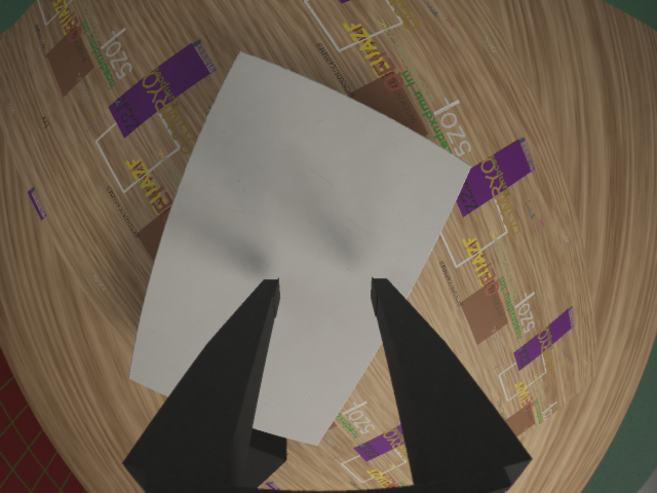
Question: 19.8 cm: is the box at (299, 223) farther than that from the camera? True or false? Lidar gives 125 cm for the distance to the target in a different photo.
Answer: False

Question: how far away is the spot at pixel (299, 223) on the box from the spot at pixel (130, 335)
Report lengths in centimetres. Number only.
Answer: 17.2

